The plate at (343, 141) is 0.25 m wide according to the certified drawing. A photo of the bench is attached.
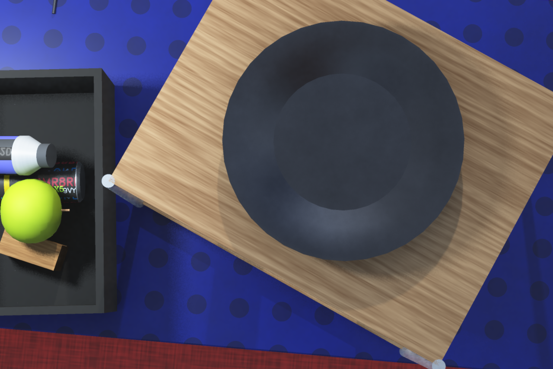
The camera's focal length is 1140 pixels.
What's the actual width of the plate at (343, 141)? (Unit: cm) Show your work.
Physical size = 25.0 cm (as stated)
Answer: 25.0 cm
